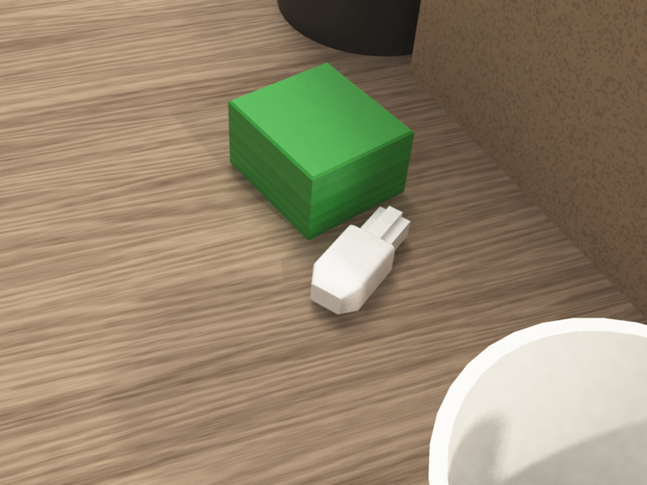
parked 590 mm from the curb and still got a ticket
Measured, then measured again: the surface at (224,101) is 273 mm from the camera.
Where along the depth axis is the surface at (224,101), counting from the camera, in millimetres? 273 mm
